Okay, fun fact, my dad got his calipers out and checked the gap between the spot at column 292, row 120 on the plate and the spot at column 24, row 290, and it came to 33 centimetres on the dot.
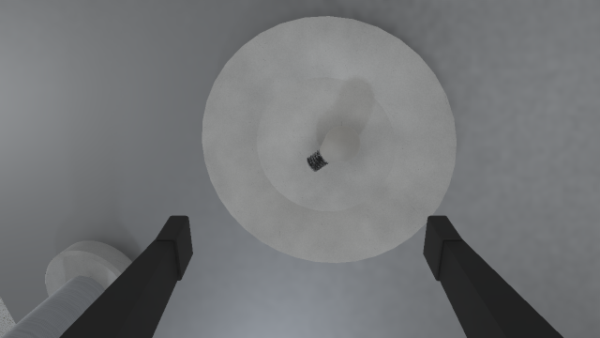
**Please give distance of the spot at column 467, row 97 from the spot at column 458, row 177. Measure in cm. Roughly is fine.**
6 centimetres

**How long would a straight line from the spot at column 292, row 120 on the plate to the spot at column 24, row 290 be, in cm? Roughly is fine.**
33 centimetres

